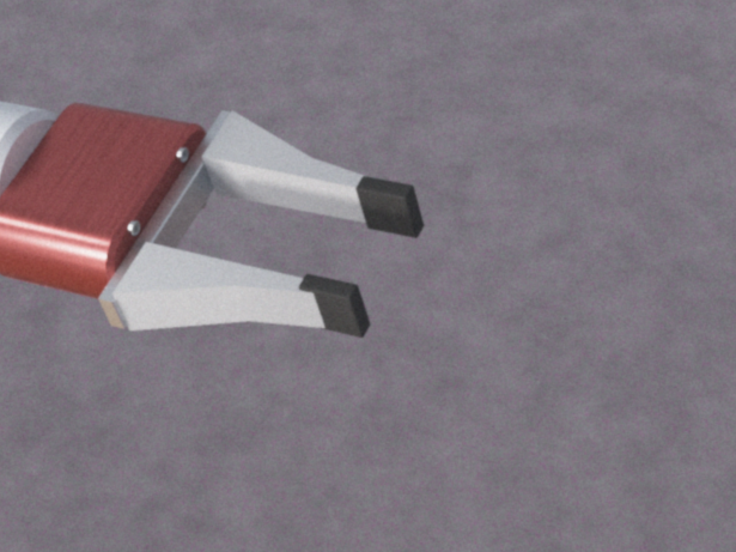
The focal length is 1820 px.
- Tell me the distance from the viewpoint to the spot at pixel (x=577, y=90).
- 268 centimeters
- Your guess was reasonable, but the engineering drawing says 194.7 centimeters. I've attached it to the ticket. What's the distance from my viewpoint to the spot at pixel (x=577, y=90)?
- 194.7 centimeters
